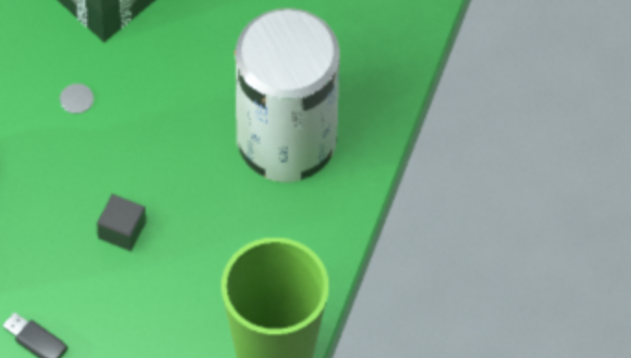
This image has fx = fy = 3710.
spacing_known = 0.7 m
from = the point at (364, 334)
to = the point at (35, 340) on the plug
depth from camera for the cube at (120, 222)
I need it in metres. 1.76 m
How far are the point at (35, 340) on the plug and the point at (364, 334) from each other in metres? 0.7 m
